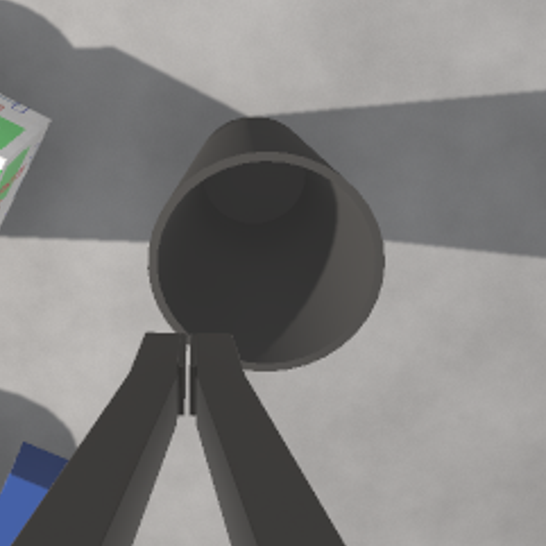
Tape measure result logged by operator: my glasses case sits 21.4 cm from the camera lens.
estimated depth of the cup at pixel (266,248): 31.2 cm
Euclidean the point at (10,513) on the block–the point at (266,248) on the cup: 18.5 cm
